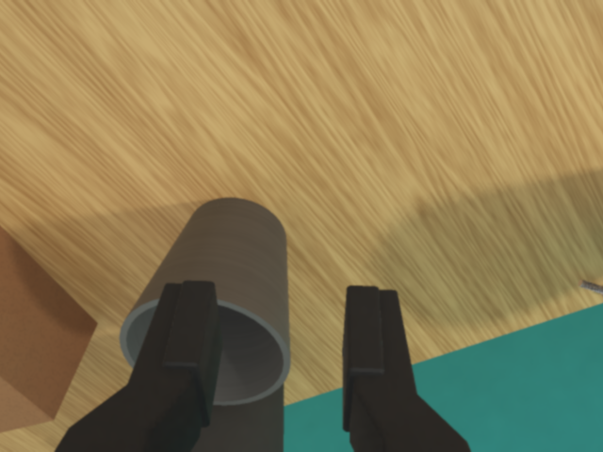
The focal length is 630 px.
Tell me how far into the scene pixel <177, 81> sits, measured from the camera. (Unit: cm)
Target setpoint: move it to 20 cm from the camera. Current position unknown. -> Approx. 27.5 cm
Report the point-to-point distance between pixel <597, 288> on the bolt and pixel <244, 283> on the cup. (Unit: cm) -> Approx. 18.6 cm
